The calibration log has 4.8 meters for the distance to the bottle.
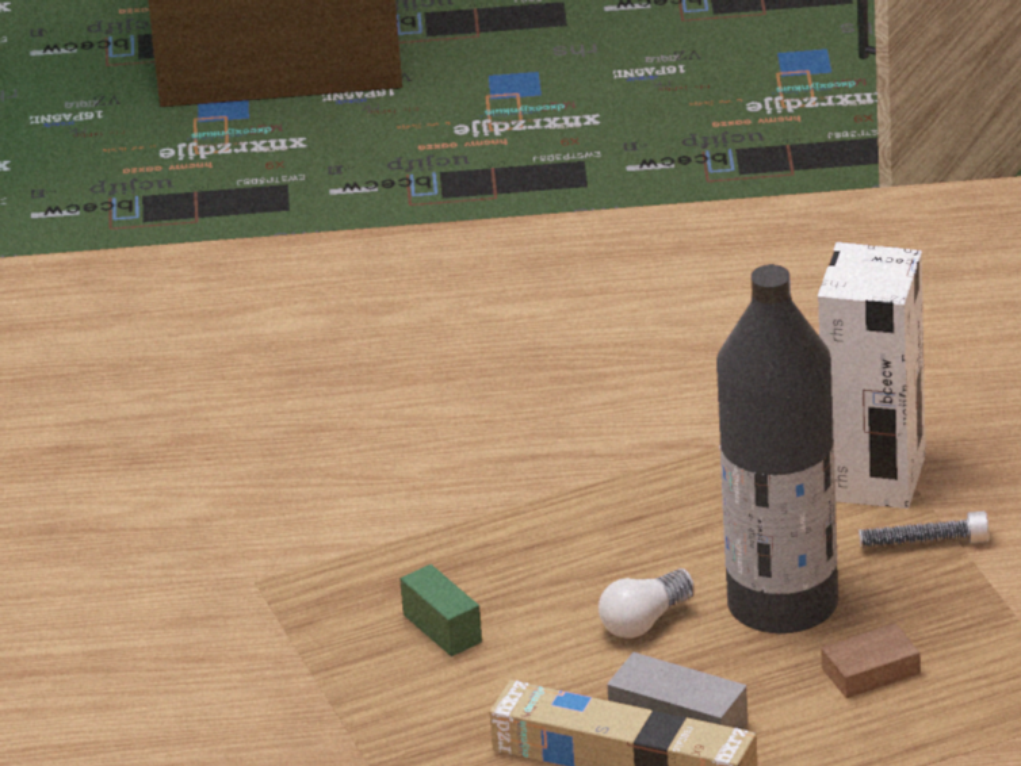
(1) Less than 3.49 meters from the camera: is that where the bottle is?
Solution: no
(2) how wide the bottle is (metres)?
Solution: 0.09 meters
